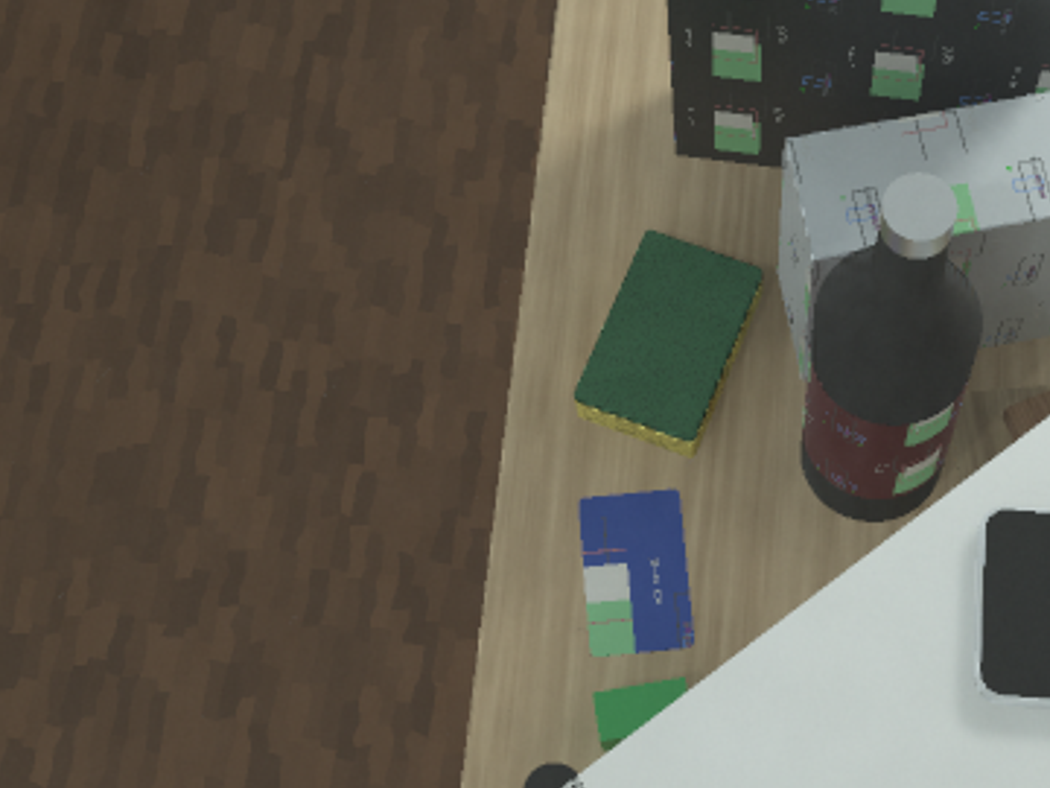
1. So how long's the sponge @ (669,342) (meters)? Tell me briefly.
around 0.11 m
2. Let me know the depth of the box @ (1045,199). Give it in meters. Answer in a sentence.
The box @ (1045,199) sits about 0.96 m away.
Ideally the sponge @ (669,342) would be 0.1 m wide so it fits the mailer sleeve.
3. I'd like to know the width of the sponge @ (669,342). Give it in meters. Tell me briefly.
Something like 0.07 m.
